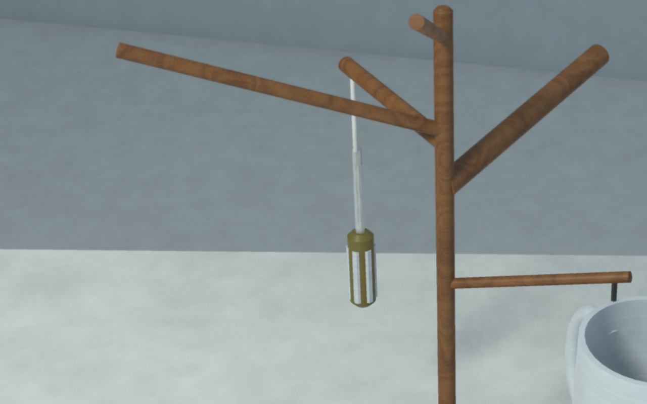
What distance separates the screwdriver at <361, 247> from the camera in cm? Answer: Its depth is about 89.5 cm.
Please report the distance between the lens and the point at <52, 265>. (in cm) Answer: Looks like 117.9 cm.
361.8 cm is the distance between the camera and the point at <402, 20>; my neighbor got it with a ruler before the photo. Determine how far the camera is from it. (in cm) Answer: It's 361.8 cm.
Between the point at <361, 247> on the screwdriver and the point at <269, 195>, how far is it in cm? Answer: 214.2 cm
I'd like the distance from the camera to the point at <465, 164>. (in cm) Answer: The camera is 78.6 cm from the point at <465, 164>.
